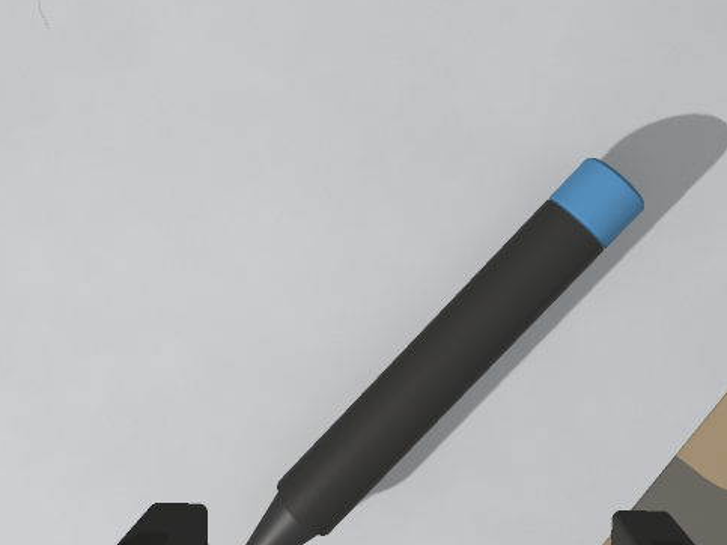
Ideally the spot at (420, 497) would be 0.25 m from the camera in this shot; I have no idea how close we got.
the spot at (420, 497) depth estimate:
0.187 m
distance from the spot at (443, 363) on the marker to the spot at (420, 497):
0.047 m
